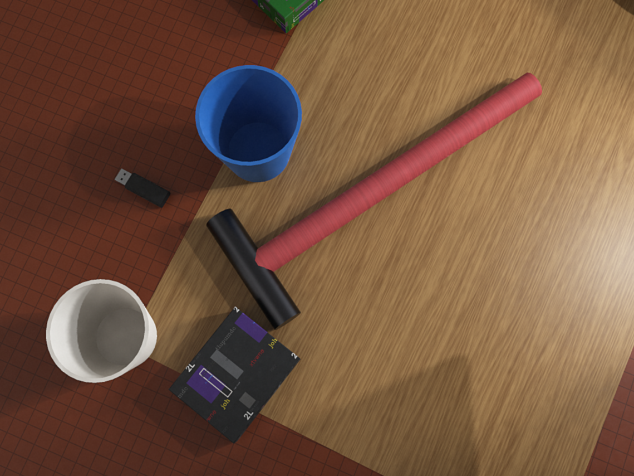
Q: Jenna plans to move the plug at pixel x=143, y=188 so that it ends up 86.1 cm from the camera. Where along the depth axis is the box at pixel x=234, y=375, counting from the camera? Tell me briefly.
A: Estimated at 56.6 cm.
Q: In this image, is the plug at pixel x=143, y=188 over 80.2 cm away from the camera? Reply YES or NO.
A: NO
